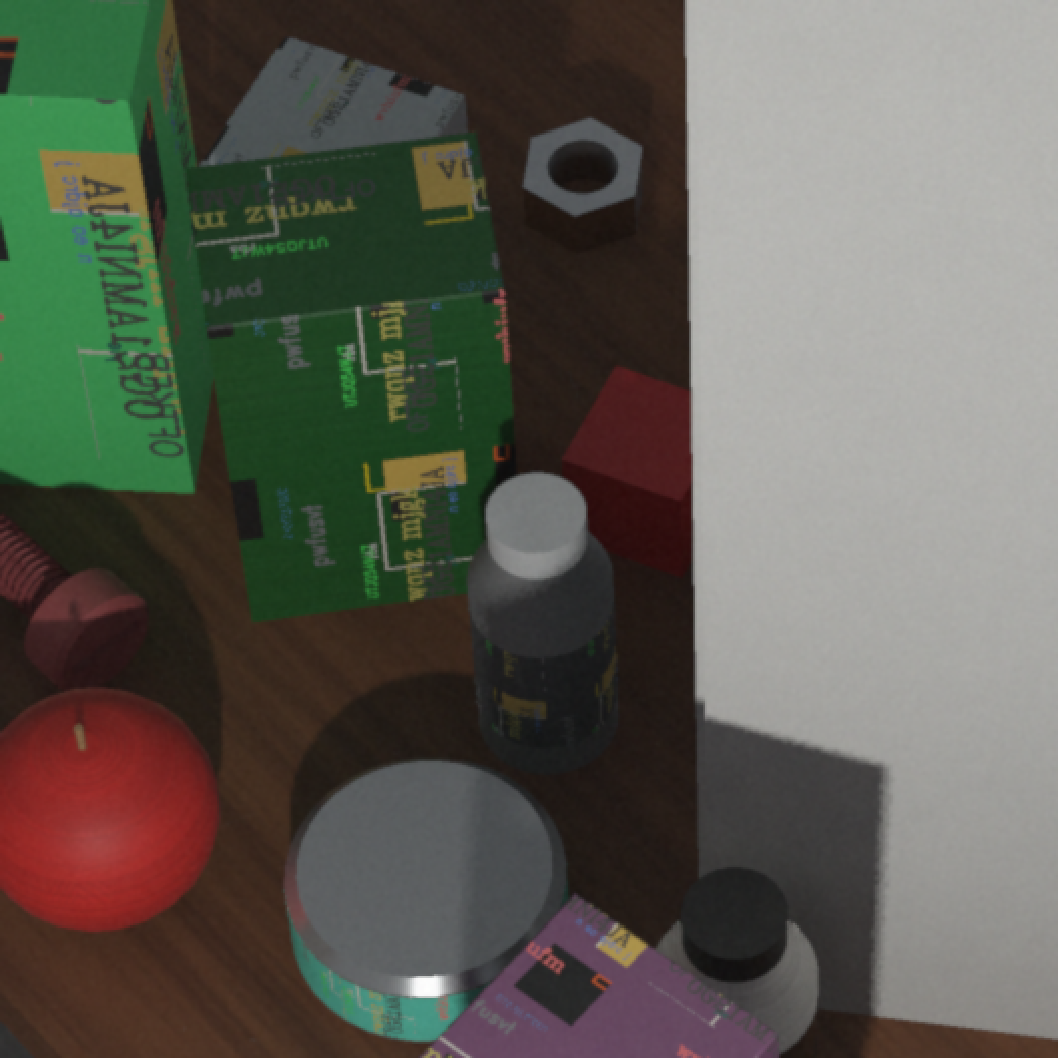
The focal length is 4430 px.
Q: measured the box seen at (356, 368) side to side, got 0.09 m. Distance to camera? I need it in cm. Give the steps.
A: Actual size ~ 9.0 cm (as stated)
Opposite edges: (217, 395), (509, 356)
Apparent size = sqrt((509 - 217)**2 + (395 - 356)**2) = 295 px
Depth = focal length * actual size / apparent size = 4430 * 9.0 / 295 = 135.2 cm
